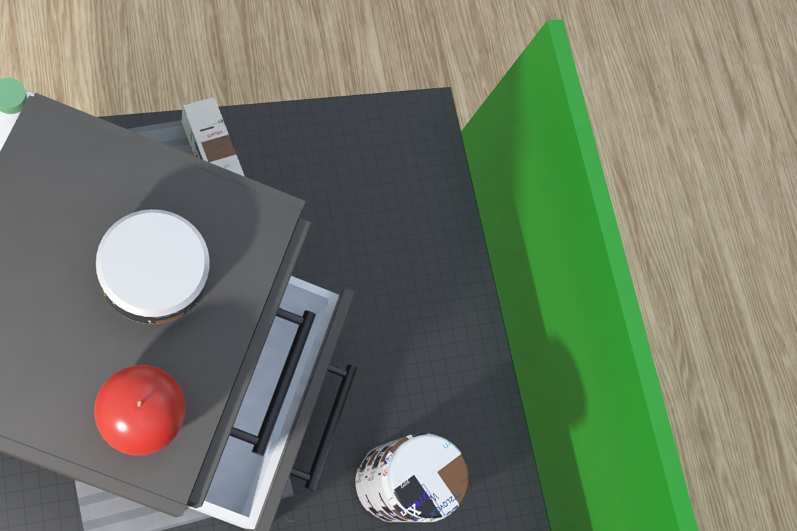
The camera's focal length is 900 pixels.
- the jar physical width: 8.2 centimeters
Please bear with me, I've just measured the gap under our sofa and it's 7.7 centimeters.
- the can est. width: 8.3 centimeters
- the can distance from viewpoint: 68.4 centimeters
